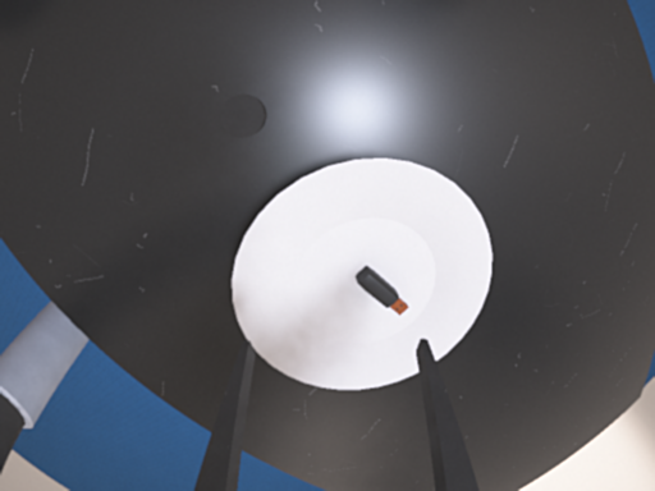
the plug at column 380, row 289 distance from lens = 18.1 cm
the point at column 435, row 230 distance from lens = 17.8 cm
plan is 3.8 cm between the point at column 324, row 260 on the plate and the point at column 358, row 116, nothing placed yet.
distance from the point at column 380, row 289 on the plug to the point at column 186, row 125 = 14.2 cm
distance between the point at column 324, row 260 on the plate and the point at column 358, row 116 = 8.3 cm
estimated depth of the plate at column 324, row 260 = 18.4 cm
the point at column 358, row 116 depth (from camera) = 15.7 cm
